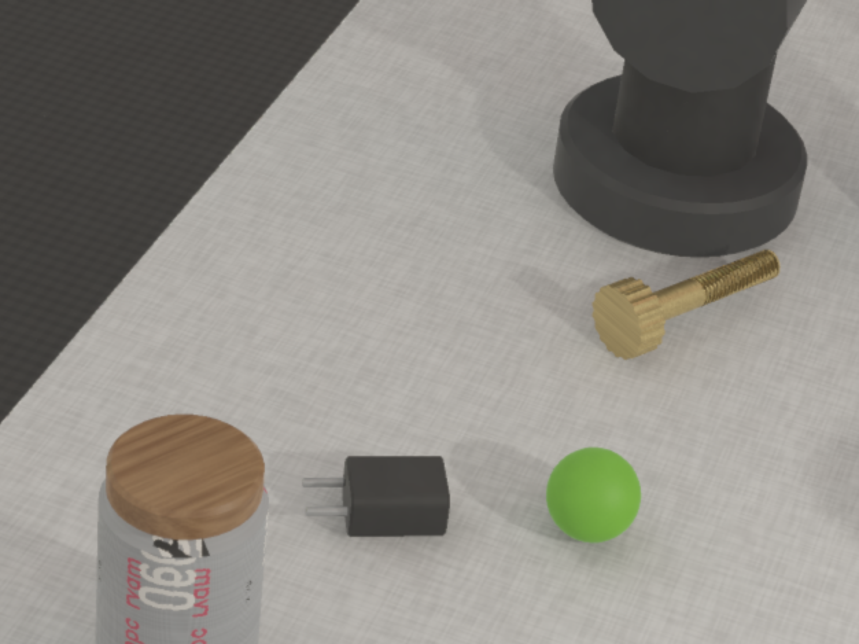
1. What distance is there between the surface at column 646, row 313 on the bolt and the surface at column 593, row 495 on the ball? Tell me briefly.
Looks like 14.3cm.
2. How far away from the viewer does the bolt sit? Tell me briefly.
It's roughly 119.4cm from the lens.
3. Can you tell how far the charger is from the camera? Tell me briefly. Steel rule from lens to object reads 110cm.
The depth is 110cm.
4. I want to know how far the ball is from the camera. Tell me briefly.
The camera is 110.2cm from the ball.
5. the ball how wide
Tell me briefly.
4.2cm
